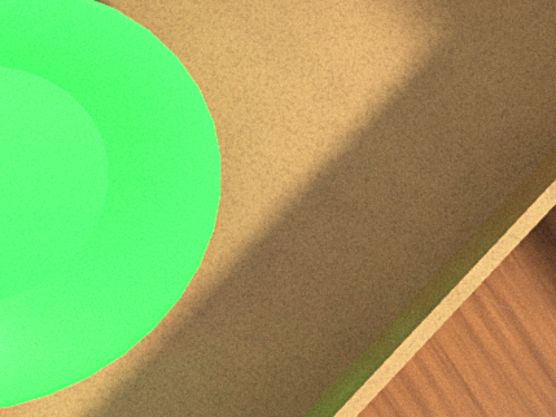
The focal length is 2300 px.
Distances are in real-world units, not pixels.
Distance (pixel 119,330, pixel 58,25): 124 millimetres
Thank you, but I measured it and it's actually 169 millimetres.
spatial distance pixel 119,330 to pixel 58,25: 169 millimetres
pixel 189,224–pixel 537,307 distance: 177 millimetres
